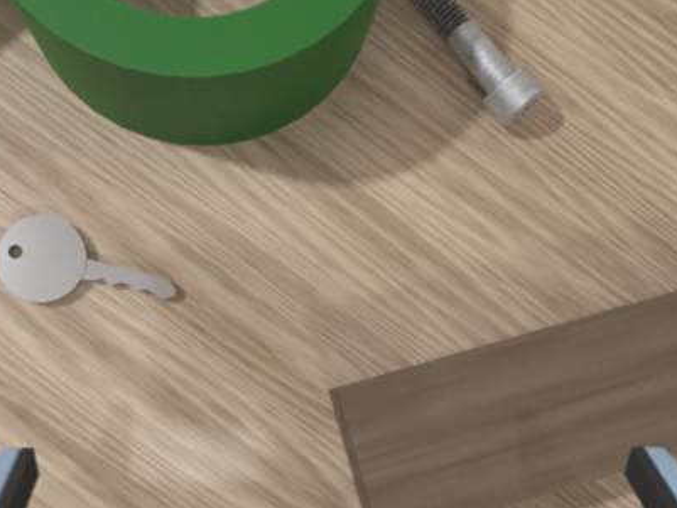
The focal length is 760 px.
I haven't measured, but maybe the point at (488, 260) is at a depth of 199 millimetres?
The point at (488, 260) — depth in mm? 227 millimetres
